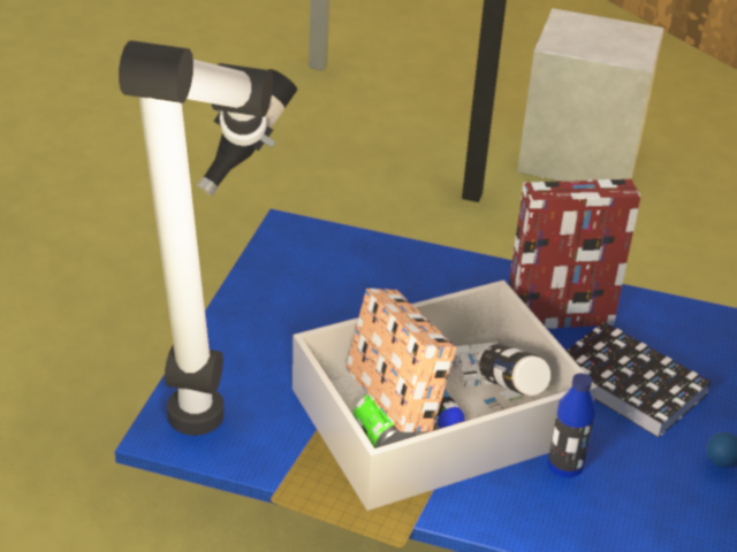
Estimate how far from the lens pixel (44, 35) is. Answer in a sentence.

It's 4.57 m away.

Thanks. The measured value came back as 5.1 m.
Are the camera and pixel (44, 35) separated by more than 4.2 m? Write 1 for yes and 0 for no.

1

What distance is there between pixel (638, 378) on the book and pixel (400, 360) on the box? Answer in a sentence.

It comes to 0.53 m.

